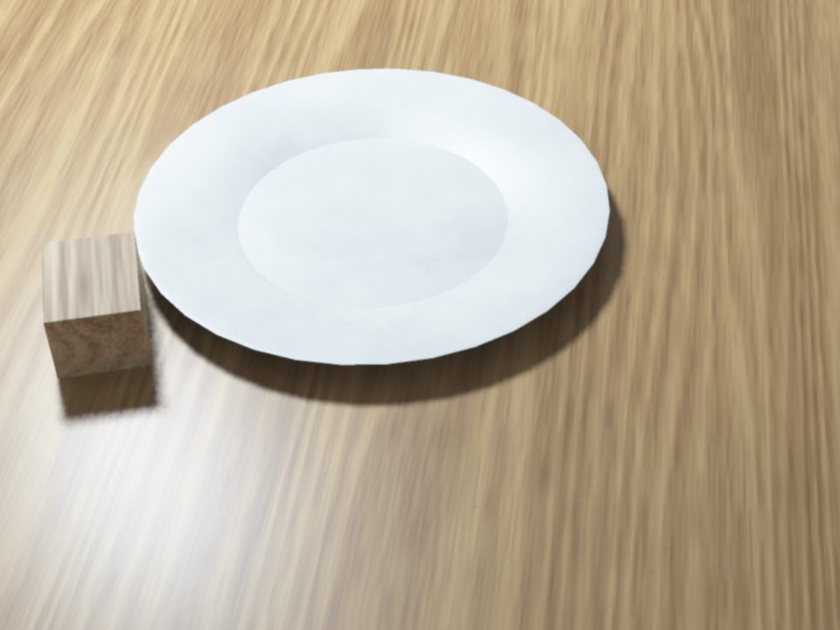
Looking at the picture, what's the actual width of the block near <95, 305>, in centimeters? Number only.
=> 4.8
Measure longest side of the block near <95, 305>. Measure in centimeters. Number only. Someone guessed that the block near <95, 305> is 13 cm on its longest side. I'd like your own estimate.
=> 6.9
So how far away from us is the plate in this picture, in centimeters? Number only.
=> 86.4
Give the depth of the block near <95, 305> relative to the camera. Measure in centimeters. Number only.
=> 76.5
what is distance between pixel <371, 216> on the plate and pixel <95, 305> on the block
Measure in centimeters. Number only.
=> 16.8
